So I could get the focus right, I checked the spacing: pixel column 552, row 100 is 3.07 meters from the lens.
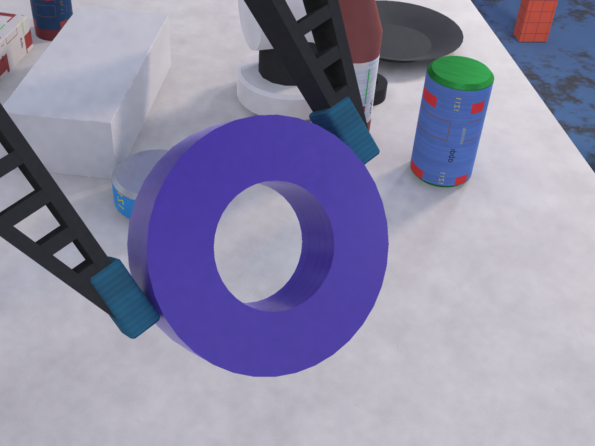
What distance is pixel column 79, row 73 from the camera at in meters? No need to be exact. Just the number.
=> 1.1
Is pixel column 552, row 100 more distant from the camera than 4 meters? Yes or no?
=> no
